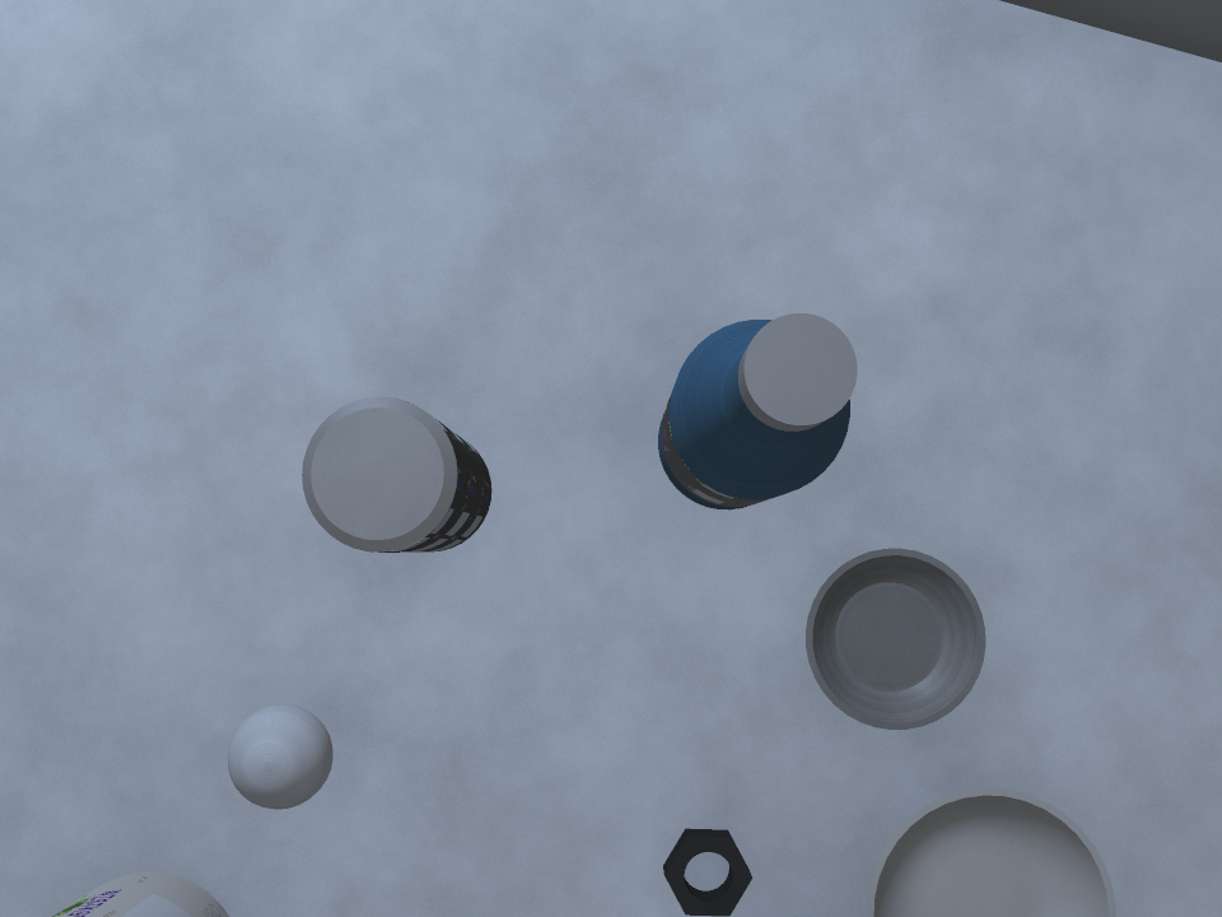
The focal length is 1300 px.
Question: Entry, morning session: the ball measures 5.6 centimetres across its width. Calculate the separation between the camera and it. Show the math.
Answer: Physical size = 5.6 cm (from the question)
Endpoints: (242, 795), (317, 719)
Apparent size = √((317 − 242)² + (795 − 719)²) = 107 px
Distance from the camera = focal length × physical size / apparent size = 1300 × 5.6 / 107 = 68.0 cm
